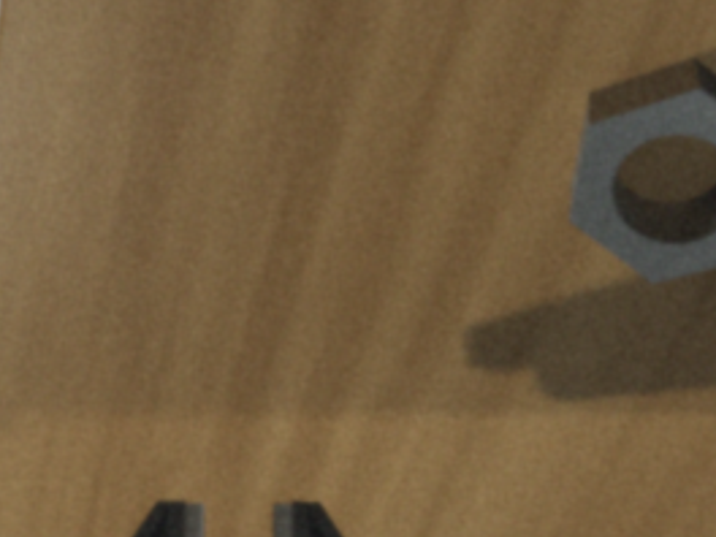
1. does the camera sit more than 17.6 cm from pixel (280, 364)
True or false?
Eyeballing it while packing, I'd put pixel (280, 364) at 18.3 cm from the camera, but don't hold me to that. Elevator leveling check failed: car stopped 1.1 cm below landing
False.
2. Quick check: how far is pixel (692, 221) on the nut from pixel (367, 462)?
5.7 cm.
